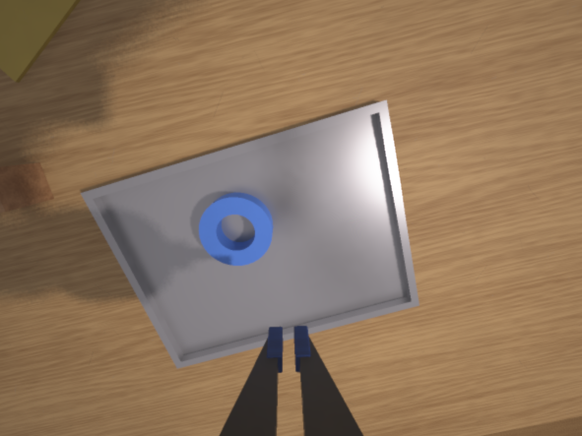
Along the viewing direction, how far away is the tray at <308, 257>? about 249 mm
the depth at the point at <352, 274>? about 255 mm
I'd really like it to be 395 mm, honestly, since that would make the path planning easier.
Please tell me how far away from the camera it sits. about 255 mm
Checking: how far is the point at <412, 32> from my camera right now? about 200 mm
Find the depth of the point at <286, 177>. about 226 mm
